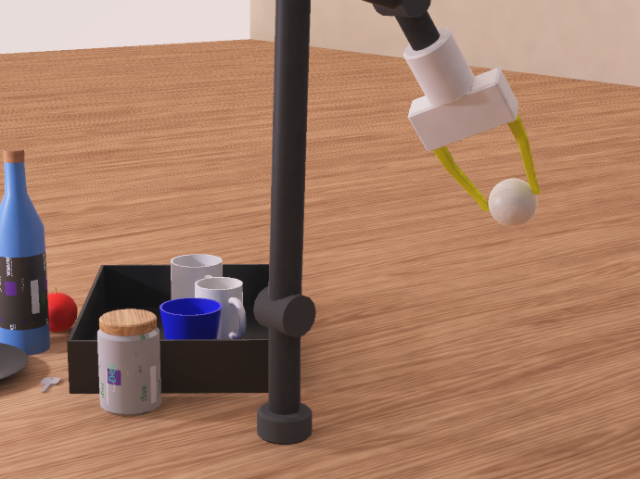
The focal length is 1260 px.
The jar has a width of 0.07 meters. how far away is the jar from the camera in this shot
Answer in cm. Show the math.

Physical span = 7.0 cm (as stated)
Endpoints: (98, 364), (159, 361)
Apparent span = sqrt((159 - 98)**2 + (364 - 361)**2) = 61 px
Distance = focal length * physical span / apparent span = 1260 * 7.0 / 61 = 144.6 cm
